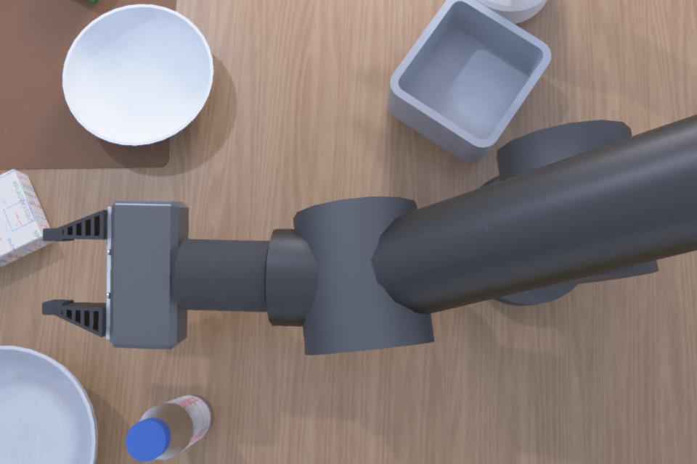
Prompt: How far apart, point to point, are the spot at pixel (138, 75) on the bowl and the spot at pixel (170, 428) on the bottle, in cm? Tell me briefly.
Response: Just about 37.2 cm.

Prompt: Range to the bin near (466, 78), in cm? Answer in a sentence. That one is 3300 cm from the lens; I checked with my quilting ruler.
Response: 3300 cm can't be right. It looks like about 62.6 cm.

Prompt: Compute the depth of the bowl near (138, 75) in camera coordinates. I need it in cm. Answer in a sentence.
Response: The camera is 62.6 cm from the bowl near (138, 75).

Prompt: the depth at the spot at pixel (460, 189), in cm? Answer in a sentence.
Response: That's 60.8 cm.

